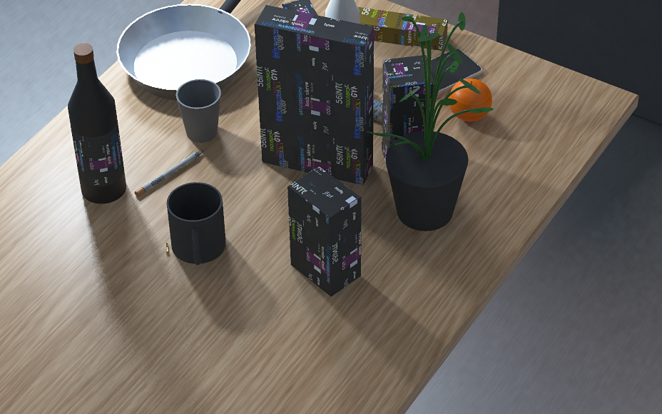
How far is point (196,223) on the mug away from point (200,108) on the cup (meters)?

0.27

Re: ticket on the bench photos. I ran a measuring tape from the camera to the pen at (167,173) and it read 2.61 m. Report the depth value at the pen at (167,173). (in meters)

2.61

